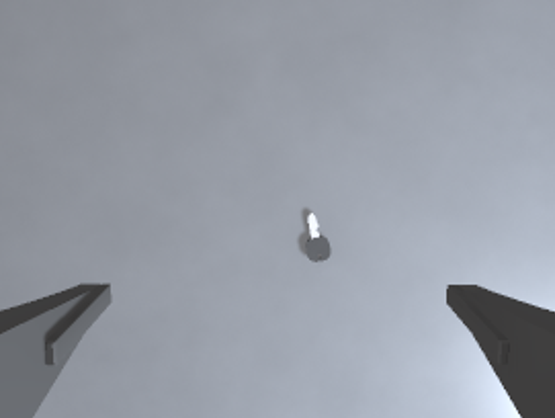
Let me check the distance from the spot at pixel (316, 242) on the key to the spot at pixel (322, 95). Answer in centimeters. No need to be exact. Approximately 12 cm.
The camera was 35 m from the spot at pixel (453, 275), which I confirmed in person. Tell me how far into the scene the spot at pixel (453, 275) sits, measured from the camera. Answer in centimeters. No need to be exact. It looks closer to 35 cm, so I'd double-check that 35 m.
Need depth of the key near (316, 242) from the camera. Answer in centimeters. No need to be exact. Approximately 34 cm.
